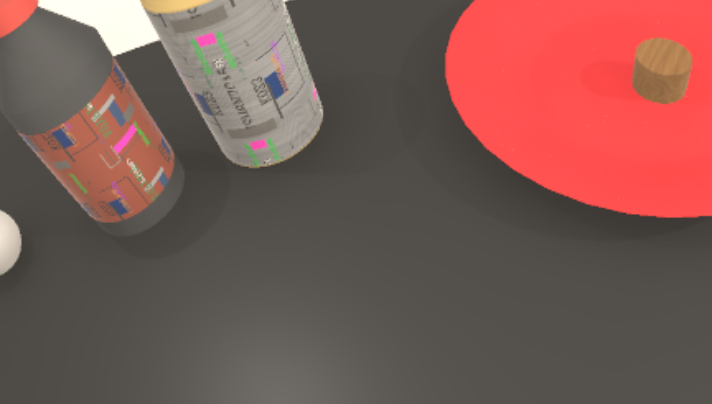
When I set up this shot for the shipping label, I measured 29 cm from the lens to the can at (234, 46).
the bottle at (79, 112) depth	28.6 cm.
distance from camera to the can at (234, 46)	29 cm.
